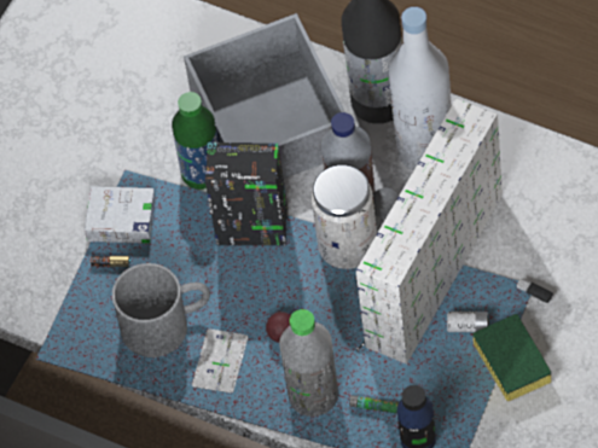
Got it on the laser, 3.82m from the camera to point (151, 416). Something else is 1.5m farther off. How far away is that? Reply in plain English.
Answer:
That would be 5.32m.
